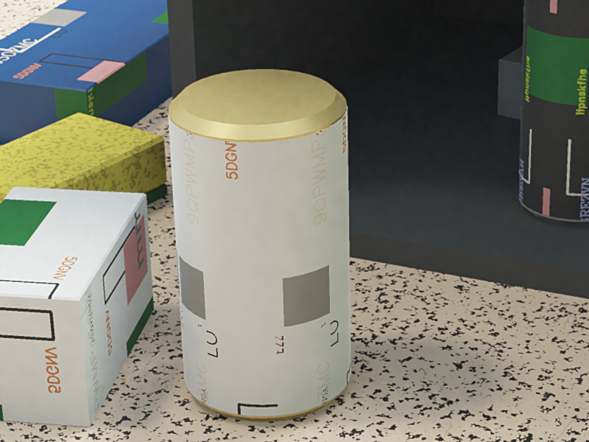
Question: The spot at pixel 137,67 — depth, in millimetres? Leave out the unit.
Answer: 949

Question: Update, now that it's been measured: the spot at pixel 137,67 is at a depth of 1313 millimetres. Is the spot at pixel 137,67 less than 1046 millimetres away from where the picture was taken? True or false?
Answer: False

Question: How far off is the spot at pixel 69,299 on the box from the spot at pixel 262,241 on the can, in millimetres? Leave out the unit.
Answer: 105

